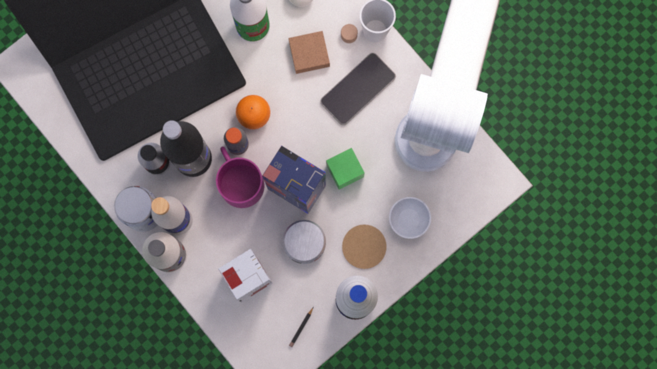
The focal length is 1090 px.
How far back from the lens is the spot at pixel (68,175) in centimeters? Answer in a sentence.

The z-distance from the camera to the spot at pixel (68,175) is 302 centimetres.

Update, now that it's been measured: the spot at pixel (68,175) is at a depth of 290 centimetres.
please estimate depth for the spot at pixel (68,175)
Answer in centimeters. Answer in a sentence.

Seen from the camera, the spot at pixel (68,175) lies at a depth of 290 centimetres.

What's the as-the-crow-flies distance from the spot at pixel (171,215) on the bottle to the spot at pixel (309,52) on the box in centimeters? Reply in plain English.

Straight-line distance, the spot at pixel (171,215) on the bottle to the spot at pixel (309,52) on the box: 43 centimetres.

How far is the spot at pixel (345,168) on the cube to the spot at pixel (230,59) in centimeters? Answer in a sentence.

A straight line from the spot at pixel (345,168) on the cube to the spot at pixel (230,59) would be 32 centimetres long.

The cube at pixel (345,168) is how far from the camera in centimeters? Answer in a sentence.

Relative to the camera, the cube at pixel (345,168) sits at a depth of 205 centimetres.

